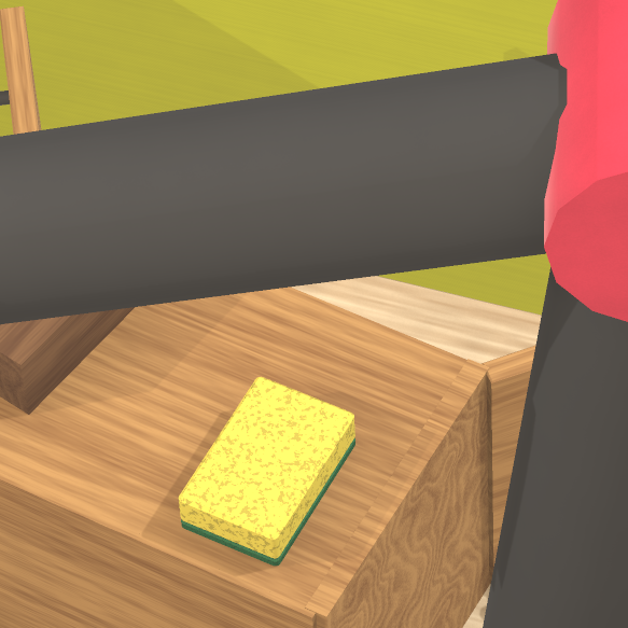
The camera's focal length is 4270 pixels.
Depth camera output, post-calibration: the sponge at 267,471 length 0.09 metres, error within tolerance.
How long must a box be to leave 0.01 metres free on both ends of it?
0.11 metres.
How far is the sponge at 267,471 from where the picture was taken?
2.14 metres.
